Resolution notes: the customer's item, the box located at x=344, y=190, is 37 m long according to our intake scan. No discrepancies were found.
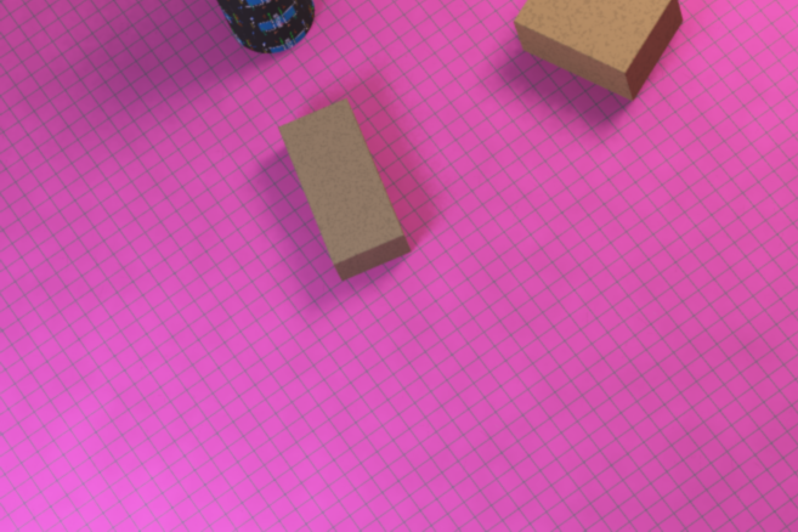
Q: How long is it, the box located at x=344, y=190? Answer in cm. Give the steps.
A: 37 m can't be right, so I'll go by the picture.
Distance from the camera ~ 346.8 cm
Opposite edges: (312, 113), (375, 266)
Size in pixels = sqrt((375 - 312)**2 + (266 - 113)**2) = 165 px
Focal length ~ 3550 px
Real size = distance from the camera * size in pixels / focal length = 346.8 * 165 / 3550 = 16.1 cm
